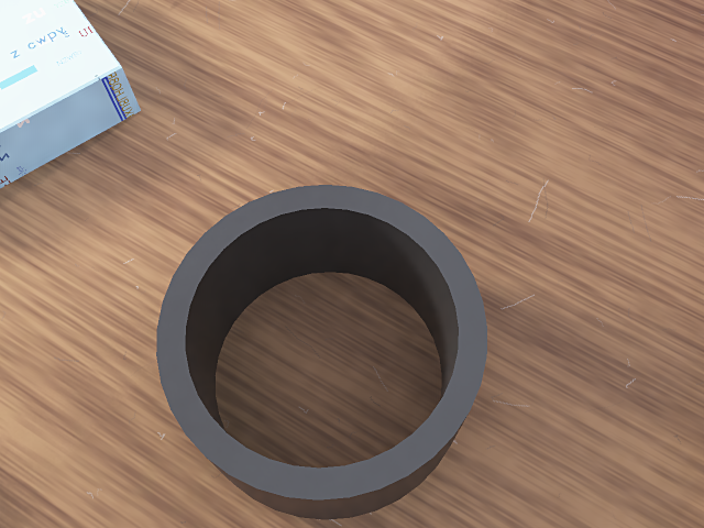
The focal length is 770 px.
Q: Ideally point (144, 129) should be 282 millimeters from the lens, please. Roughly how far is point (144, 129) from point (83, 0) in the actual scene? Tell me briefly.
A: The direct distance between point (144, 129) and point (83, 0) works out to 73 millimeters.
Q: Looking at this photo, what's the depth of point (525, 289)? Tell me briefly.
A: The range from the camera to point (525, 289) is 269 millimeters.
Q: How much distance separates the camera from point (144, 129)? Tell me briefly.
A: The camera sees point (144, 129) at a depth of 299 millimeters.
